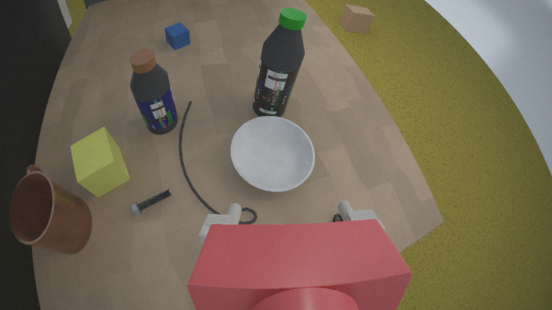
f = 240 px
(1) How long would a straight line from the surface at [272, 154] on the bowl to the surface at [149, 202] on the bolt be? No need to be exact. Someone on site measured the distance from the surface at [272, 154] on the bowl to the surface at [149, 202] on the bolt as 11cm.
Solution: It's 11cm, as stated.
